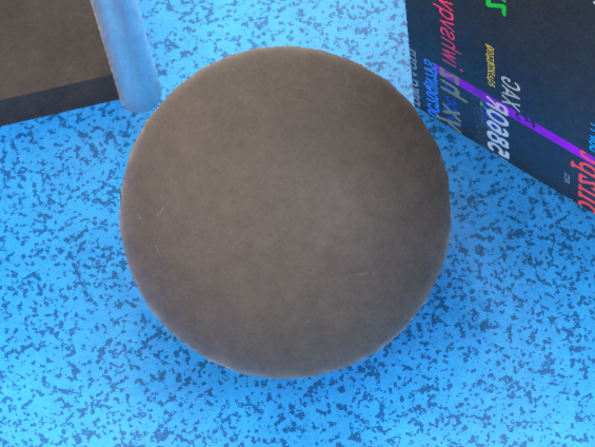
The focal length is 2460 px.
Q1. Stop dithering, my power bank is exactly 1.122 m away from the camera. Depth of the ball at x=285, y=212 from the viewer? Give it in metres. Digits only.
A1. 0.461

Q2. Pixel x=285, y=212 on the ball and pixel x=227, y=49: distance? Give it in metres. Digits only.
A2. 0.099

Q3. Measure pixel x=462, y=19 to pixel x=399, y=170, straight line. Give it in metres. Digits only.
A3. 0.04

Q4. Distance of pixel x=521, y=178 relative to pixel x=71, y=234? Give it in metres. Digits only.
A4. 0.098

